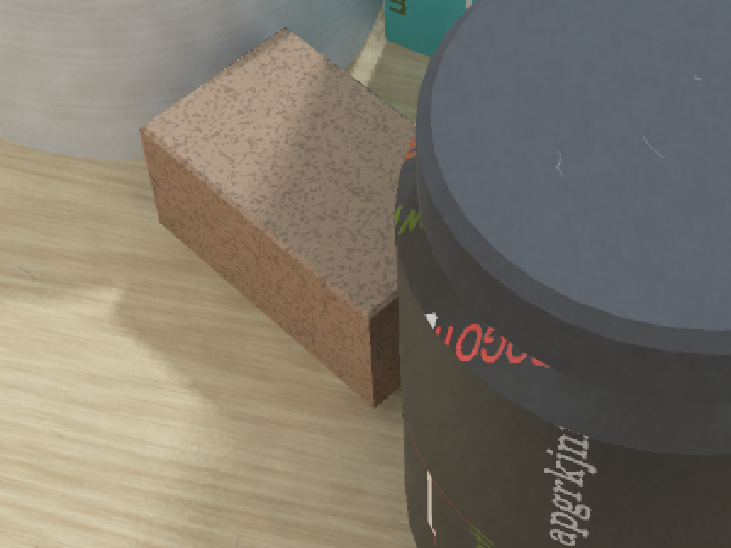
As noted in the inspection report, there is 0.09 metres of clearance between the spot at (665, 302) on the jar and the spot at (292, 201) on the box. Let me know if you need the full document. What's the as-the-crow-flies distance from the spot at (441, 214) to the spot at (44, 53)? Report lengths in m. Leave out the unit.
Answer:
0.108
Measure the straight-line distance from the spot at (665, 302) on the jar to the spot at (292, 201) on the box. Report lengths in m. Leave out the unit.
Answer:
0.09
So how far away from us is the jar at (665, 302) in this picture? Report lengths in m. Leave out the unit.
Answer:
0.155
